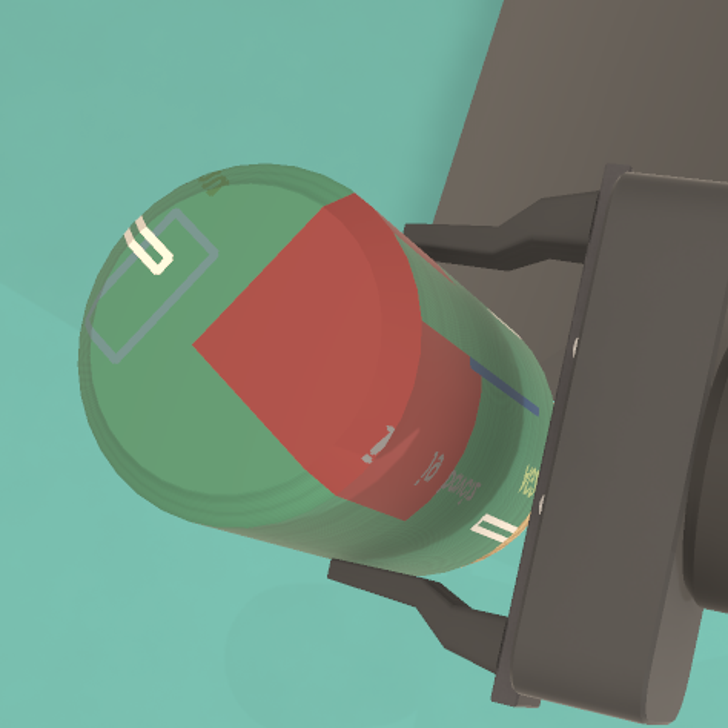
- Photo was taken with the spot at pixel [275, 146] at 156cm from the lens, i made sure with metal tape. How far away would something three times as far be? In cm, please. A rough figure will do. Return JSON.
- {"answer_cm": 468}
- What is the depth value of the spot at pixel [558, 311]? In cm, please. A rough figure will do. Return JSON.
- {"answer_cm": 74}
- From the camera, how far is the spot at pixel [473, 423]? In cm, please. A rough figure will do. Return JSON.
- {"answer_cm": 42}
